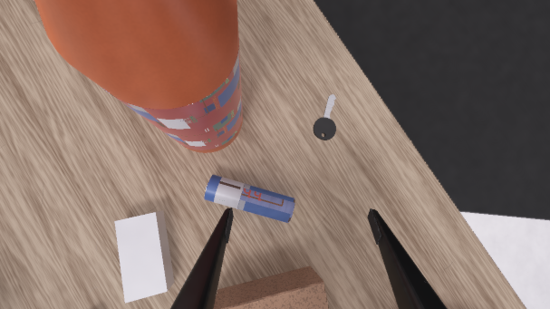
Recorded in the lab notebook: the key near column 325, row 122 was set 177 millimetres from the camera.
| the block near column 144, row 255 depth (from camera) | 140 millimetres |
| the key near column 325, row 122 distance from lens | 177 millimetres |
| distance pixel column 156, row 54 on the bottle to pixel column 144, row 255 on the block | 125 millimetres |
